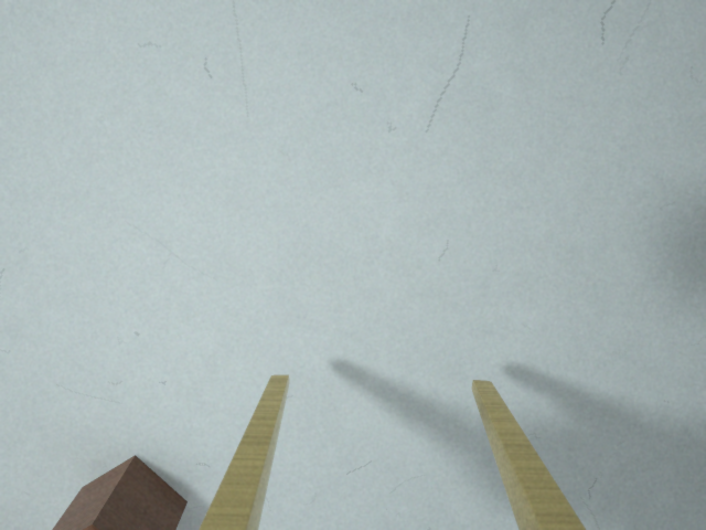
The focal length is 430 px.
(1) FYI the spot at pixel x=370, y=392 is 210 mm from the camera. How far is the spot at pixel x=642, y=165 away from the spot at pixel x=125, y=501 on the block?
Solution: 274 mm
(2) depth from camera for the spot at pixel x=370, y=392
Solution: 210 mm
